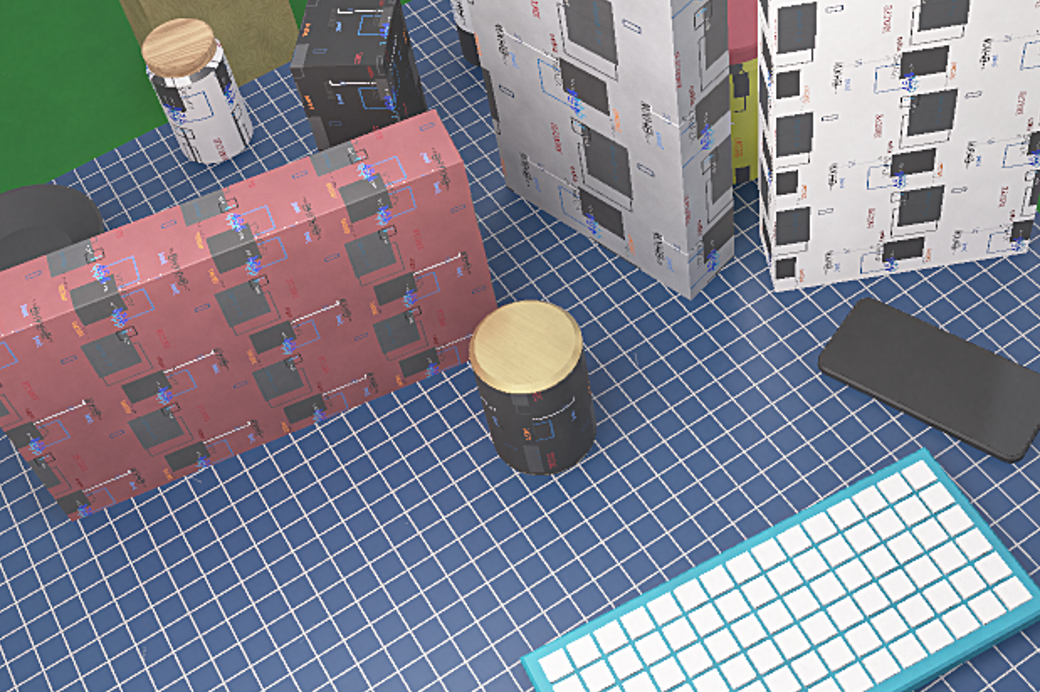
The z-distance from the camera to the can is 913 mm.
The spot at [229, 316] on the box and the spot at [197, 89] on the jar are 292 mm apart.
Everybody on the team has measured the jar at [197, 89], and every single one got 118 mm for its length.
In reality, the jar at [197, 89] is 58 mm wide.
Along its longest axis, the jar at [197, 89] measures 118 mm.
